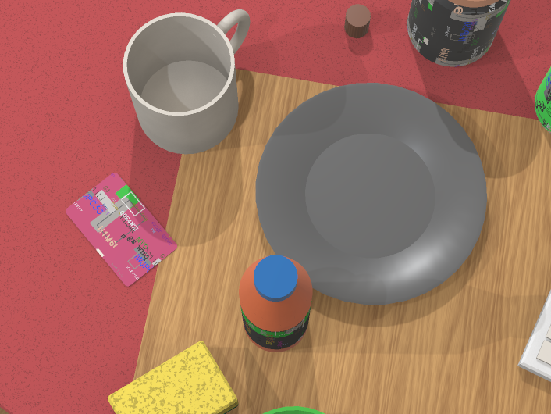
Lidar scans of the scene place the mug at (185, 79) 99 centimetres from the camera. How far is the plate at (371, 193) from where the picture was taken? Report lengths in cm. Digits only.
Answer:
96.1
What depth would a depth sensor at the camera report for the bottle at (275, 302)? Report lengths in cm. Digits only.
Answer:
79.5
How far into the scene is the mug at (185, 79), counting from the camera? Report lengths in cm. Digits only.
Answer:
99
